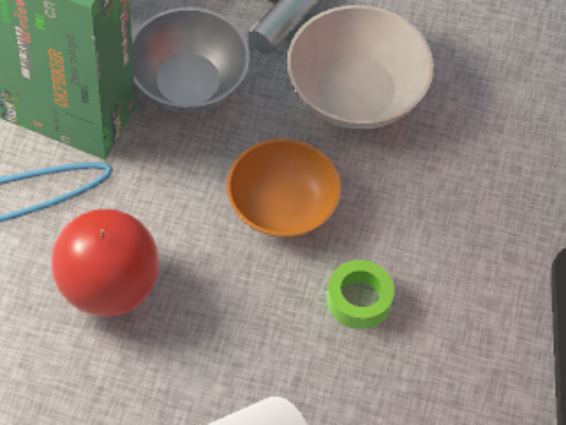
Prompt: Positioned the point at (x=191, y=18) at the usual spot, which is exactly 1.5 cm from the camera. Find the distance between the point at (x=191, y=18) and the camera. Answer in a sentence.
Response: I think there's been a mix-up: it looks like 1.5 metres, not 1.5 cm.

